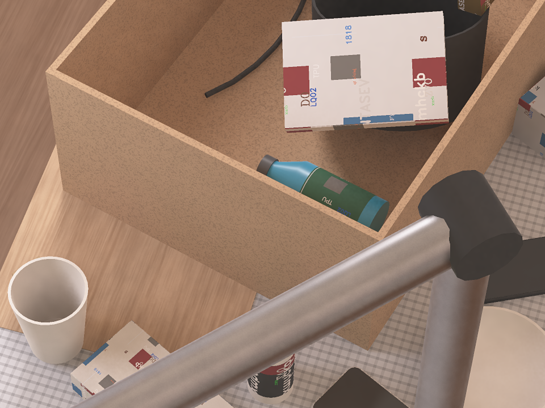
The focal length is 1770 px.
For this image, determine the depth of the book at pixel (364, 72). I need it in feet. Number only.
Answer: 6.2
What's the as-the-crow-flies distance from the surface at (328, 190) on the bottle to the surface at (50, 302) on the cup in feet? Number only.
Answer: 1.1
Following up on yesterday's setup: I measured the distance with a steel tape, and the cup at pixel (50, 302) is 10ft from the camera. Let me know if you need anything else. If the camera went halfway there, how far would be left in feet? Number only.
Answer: 5
